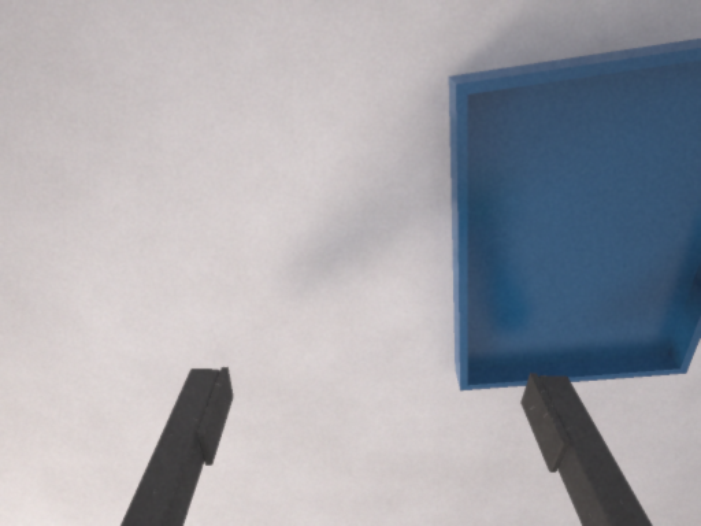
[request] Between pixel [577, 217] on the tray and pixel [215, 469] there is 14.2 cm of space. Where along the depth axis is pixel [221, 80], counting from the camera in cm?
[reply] Pixel [221, 80] is at a depth of 8.2 cm.
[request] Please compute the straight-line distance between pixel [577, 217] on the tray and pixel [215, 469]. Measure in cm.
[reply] The vector from pixel [577, 217] on the tray to pixel [215, 469] has a length of 14.2 cm.
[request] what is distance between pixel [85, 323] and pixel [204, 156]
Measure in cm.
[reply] In the real scene, pixel [85, 323] and pixel [204, 156] are separated by 6.3 cm, point to point.
